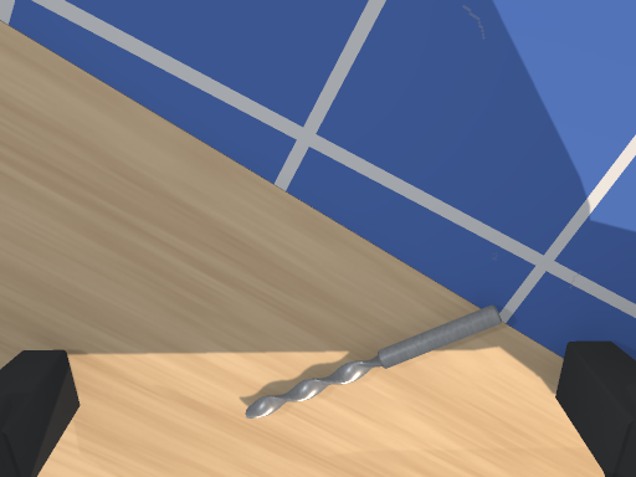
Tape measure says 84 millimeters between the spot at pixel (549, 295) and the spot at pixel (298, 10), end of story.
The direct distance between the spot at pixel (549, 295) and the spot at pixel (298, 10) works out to 84 millimeters.
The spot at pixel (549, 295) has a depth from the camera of 119 millimeters.
